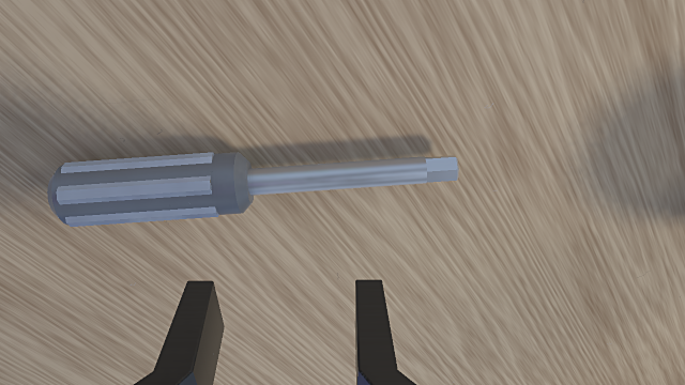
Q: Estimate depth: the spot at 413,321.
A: Approximately 24 cm
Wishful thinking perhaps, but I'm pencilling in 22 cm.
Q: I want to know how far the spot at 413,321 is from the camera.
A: Approximately 24 cm
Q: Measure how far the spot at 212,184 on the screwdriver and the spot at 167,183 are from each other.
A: Approximately 1.3 cm
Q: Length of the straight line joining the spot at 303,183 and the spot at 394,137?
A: Approximately 3.4 cm
